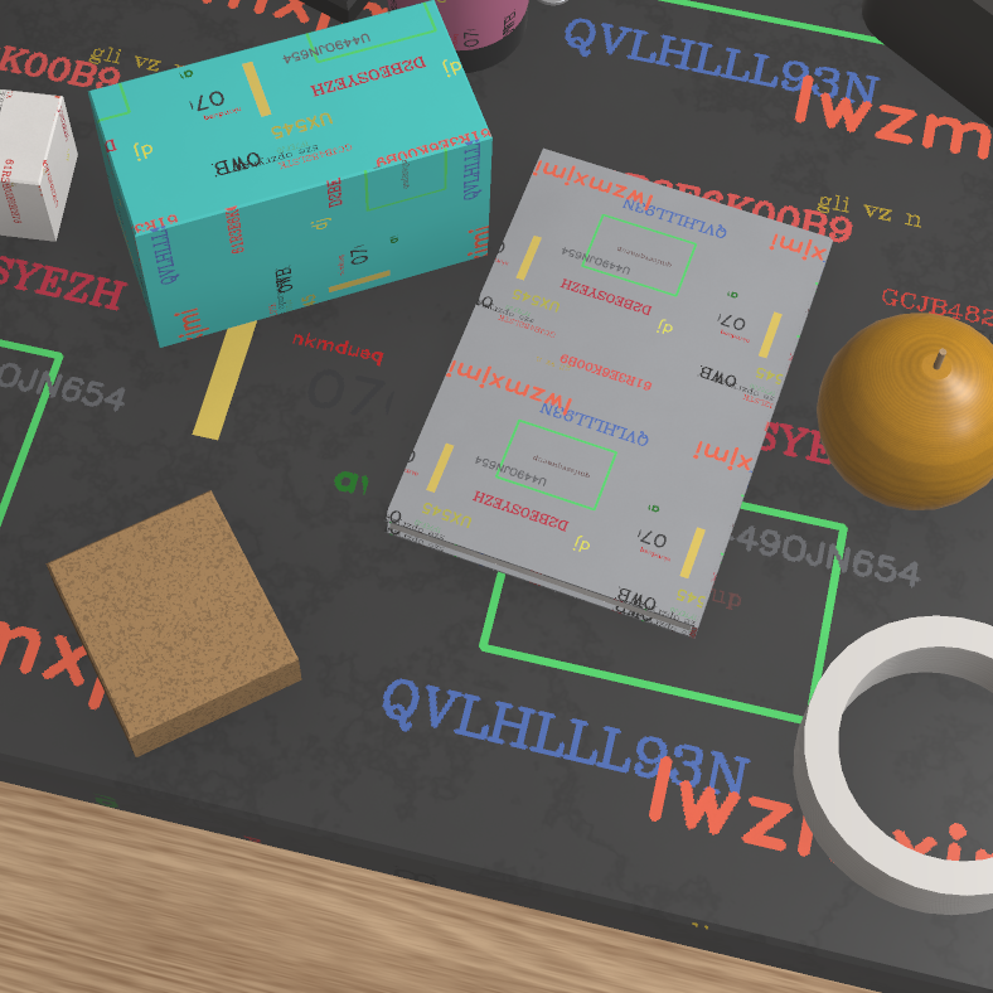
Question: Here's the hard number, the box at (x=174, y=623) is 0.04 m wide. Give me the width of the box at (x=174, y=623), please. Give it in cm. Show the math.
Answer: Actual span = 4.0 cm (your figure)
So the width is 4.0 cm.
